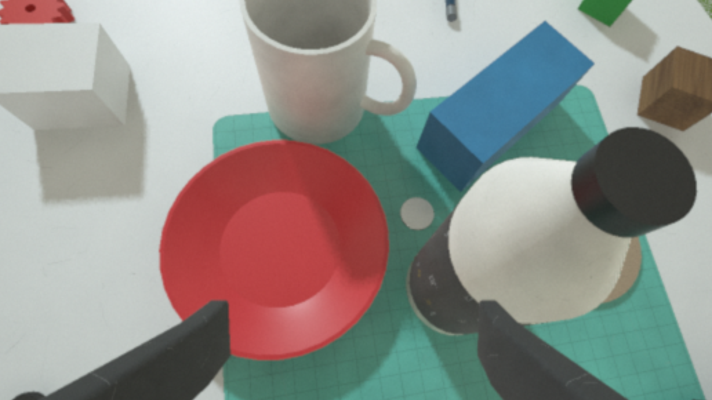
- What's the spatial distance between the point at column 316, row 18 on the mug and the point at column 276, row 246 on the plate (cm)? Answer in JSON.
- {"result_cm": 17}
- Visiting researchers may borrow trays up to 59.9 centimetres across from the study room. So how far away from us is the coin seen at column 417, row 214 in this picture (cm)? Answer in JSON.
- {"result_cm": 33.1}
